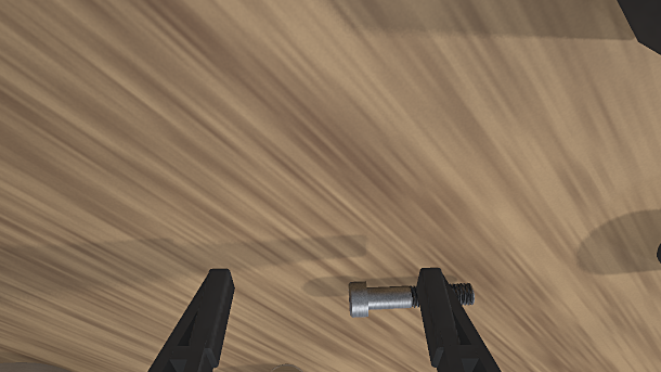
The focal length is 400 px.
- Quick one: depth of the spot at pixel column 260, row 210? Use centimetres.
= 12.3
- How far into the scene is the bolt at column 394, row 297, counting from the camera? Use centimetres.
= 13.9
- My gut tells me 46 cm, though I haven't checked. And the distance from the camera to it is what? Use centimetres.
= 13.9
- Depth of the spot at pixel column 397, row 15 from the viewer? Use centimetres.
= 8.6
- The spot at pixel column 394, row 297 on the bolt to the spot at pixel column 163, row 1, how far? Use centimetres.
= 11.2
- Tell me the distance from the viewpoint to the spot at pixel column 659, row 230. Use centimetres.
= 13.2
